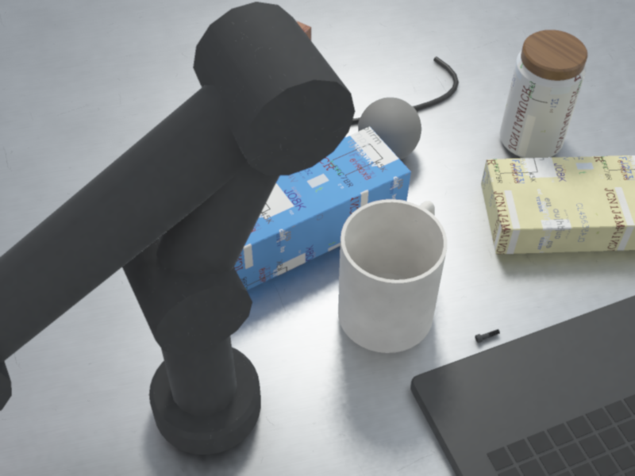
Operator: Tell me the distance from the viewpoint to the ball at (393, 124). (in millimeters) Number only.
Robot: 900
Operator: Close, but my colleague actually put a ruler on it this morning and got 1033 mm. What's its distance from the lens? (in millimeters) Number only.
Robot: 1033
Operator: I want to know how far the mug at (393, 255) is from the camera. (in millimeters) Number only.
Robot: 953
